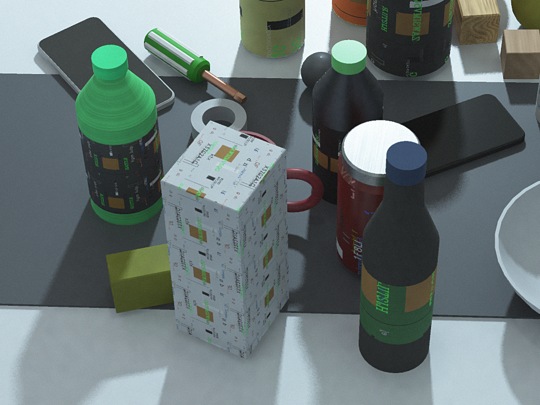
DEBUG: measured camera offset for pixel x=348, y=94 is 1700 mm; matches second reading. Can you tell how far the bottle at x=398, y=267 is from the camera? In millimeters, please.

1518

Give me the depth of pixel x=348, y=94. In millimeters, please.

1700

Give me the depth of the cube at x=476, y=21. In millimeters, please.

1989

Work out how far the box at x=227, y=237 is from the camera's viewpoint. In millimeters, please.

1521

